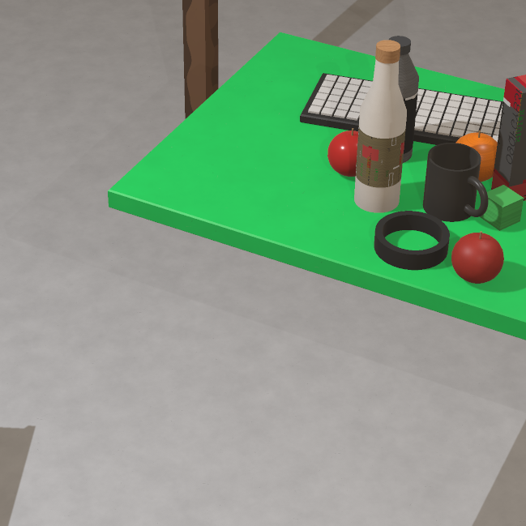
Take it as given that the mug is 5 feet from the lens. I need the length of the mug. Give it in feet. around 0.3 feet
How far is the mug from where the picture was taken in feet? 5 feet
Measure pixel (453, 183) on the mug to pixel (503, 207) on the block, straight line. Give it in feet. around 0.2 feet
